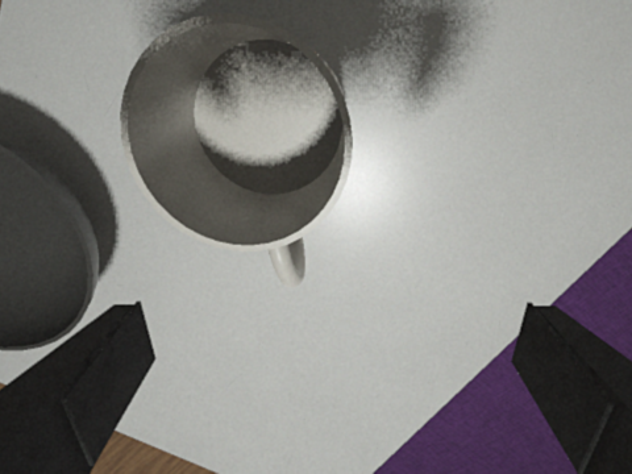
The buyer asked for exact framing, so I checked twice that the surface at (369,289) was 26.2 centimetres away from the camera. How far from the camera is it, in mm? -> It's 262 mm away.
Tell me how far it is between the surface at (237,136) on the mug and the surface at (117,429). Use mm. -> Straight line: 288 mm.
